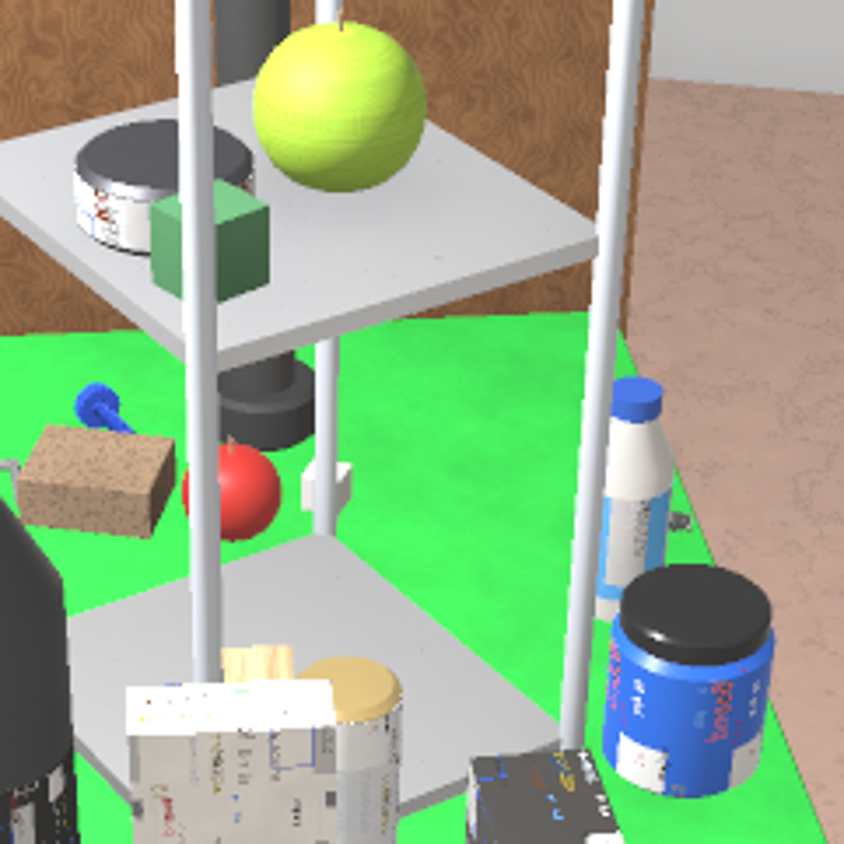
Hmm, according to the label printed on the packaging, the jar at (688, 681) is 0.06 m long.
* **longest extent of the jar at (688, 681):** 0.06 m.
